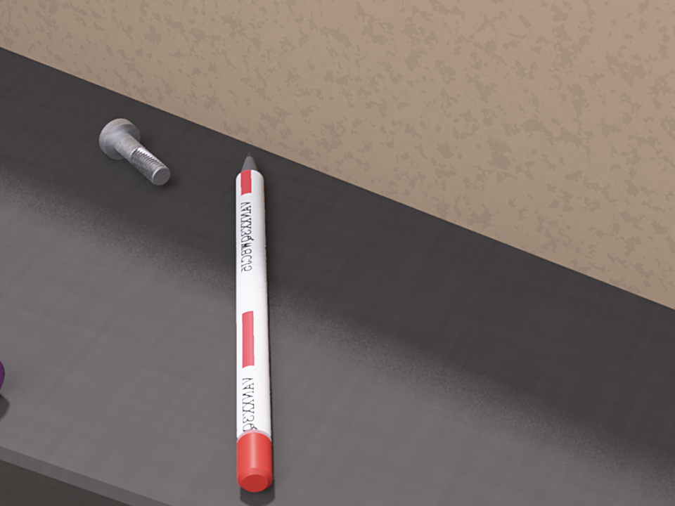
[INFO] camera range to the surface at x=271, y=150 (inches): 16.2
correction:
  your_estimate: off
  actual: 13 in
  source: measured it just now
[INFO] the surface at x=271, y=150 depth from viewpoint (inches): 13
